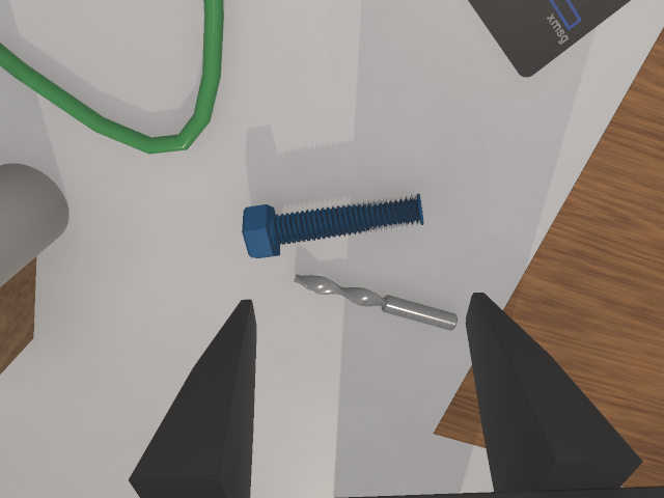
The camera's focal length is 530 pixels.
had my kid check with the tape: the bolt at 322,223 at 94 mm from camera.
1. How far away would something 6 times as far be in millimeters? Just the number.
564
